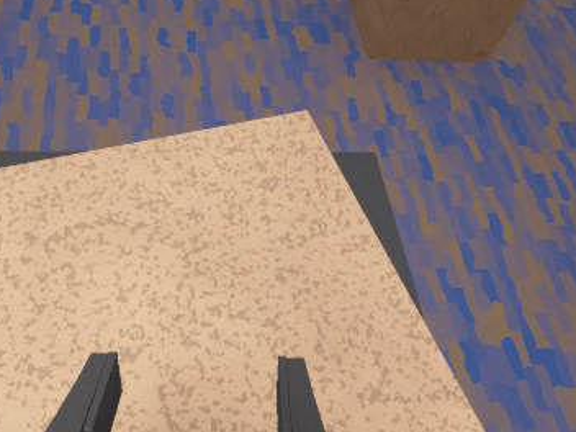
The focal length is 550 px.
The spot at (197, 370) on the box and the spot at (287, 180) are 11 centimetres apart.
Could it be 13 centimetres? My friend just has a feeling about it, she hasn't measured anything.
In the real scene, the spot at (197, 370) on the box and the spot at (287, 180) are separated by 11 centimetres, point to point.
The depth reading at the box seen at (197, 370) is 21 centimetres.
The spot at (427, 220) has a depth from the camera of 141 centimetres.
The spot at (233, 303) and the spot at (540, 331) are 125 centimetres apart.
